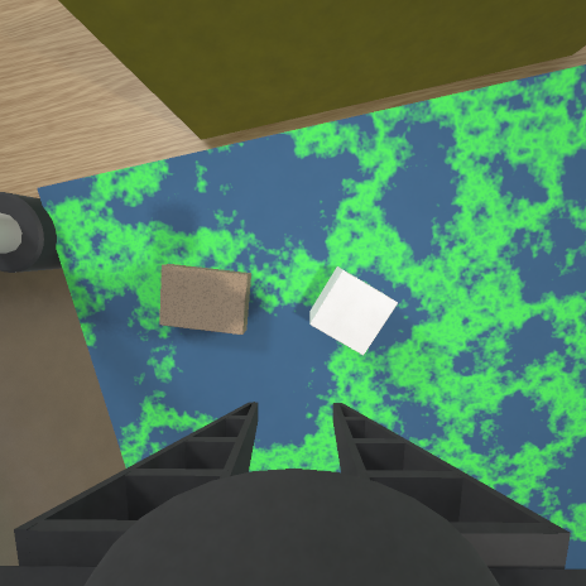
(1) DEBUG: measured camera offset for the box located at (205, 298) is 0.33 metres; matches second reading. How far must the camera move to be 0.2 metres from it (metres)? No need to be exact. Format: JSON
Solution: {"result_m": 0.13}
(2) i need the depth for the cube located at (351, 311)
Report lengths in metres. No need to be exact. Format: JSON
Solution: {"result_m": 0.28}
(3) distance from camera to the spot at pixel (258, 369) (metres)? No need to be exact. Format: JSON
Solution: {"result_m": 0.36}
